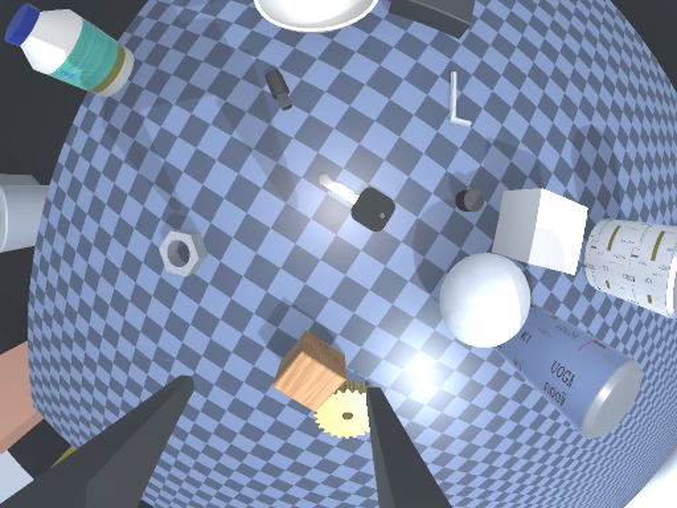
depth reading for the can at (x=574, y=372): 4.6 inches
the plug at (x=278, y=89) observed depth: 7.3 inches
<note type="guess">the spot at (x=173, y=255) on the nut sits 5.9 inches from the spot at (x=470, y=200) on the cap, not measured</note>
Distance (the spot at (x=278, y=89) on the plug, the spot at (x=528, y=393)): 14.4 inches
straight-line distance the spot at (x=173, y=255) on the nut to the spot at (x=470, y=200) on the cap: 9 inches
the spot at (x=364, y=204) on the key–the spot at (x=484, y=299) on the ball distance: 4.1 inches
